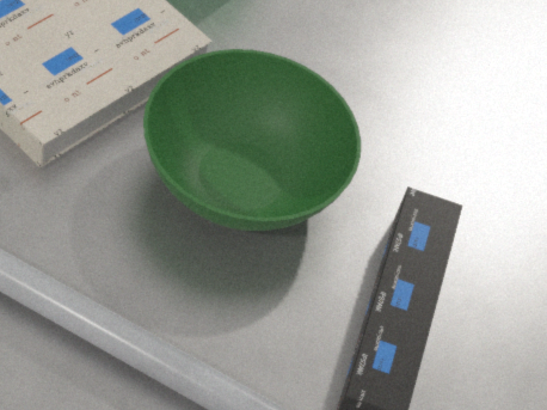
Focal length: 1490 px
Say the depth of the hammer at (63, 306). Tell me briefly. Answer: Its depth is about 974 millimeters.
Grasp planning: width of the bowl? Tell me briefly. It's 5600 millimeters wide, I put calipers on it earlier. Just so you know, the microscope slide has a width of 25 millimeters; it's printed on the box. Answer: Roughly 153 millimeters. The 5600 millimeters figure must have the wrong number or unit.
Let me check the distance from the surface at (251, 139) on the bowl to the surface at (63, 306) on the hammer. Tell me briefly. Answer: Estimated: 217 millimeters.
